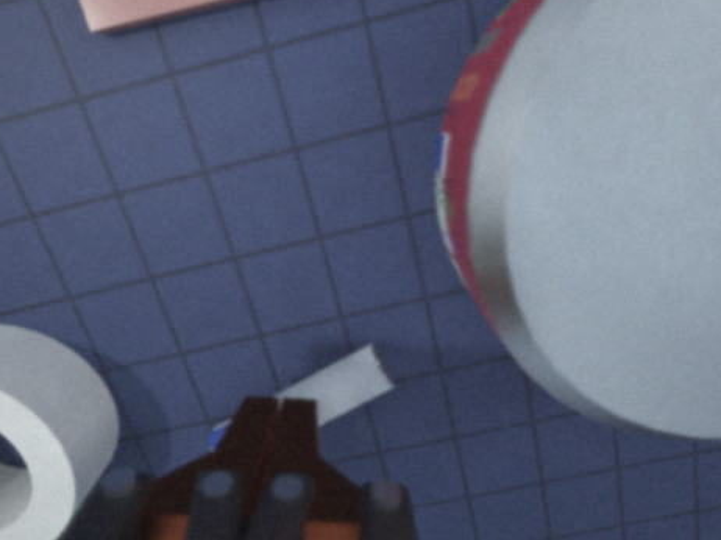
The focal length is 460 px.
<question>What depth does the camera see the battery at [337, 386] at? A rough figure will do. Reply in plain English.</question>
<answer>The battery at [337, 386] has a depth from the camera of 4 inches.</answer>
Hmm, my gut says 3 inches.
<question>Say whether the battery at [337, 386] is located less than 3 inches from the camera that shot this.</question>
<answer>No.</answer>
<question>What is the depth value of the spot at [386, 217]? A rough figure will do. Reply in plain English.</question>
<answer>The range from the camera to the spot at [386, 217] is 4 inches.</answer>
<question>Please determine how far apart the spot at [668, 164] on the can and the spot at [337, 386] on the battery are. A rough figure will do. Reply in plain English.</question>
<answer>Going straight from the spot at [668, 164] on the can to the spot at [337, 386] on the battery covers 3 inches.</answer>
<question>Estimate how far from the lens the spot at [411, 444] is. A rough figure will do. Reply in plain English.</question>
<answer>The distance from the camera to the spot at [411, 444] is 5 inches.</answer>
